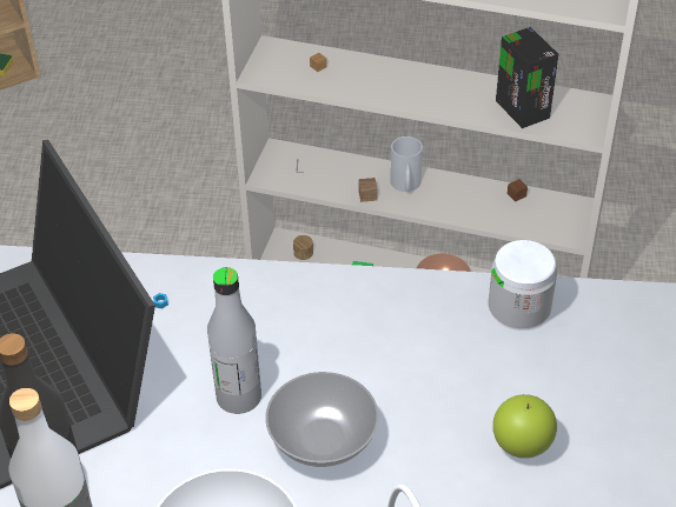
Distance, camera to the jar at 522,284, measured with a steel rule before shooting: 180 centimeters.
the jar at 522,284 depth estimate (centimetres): 180
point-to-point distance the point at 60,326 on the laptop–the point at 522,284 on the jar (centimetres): 65
